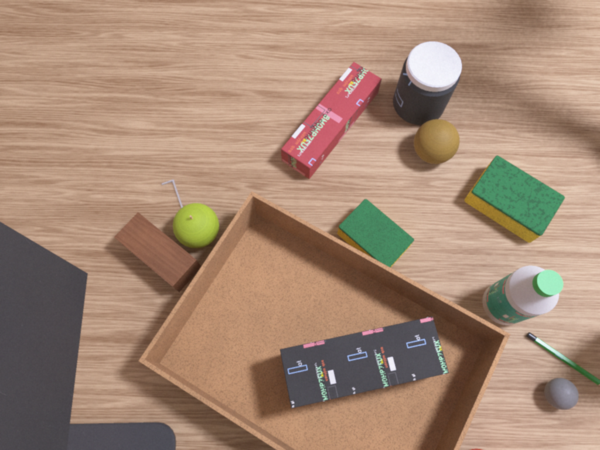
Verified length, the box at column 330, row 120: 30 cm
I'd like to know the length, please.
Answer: 30 cm
